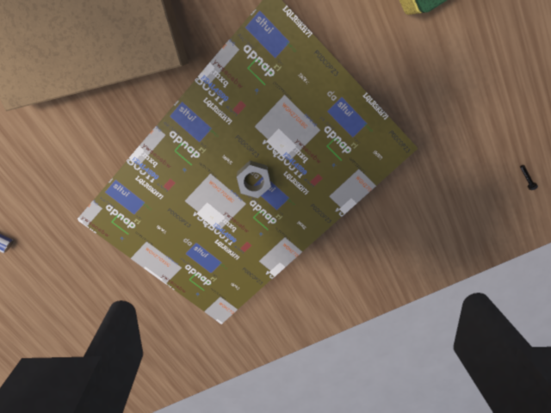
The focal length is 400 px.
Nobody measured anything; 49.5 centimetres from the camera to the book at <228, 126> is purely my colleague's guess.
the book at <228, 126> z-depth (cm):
24.2
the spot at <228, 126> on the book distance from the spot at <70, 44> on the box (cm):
9.5
